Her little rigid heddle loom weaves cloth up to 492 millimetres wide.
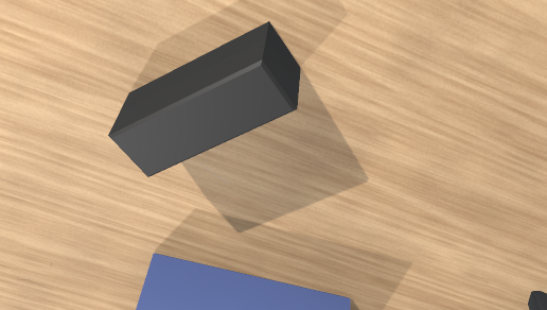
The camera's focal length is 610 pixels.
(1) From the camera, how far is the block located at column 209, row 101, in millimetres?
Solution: Roughly 176 millimetres
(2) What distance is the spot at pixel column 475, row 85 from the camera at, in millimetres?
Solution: Roughly 194 millimetres
